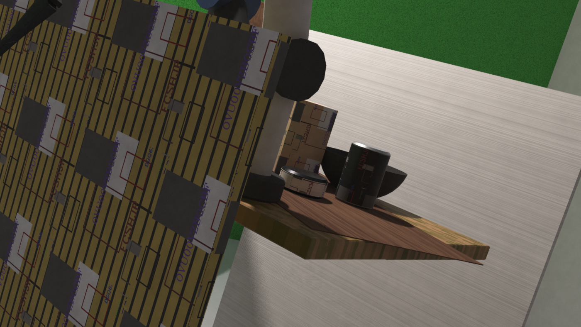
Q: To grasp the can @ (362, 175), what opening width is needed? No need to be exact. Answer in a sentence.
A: It measures about 7 centimetres.
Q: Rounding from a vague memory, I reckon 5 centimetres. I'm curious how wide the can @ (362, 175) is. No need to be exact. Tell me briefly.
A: About 7 centimetres.
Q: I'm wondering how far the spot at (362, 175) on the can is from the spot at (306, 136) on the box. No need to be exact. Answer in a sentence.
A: That's roughly 17 centimetres.
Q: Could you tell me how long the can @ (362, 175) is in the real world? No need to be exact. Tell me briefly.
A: close to 11 centimetres
